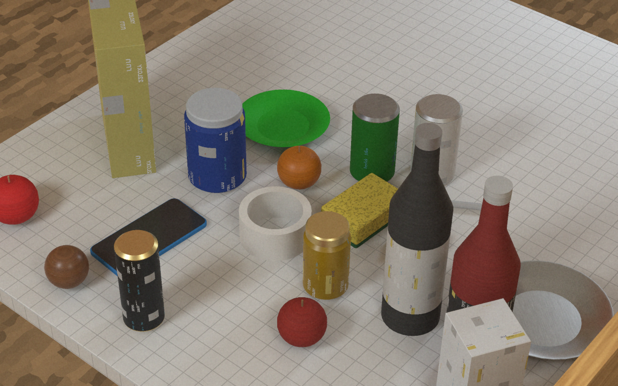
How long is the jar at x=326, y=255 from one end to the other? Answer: That's around 0.12 m.
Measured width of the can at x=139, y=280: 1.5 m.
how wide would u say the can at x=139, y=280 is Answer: Roughly 0.05 m. The 1.5 m figure must have the wrong number or unit.
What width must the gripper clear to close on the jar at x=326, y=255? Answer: 0.06 m, roughly.
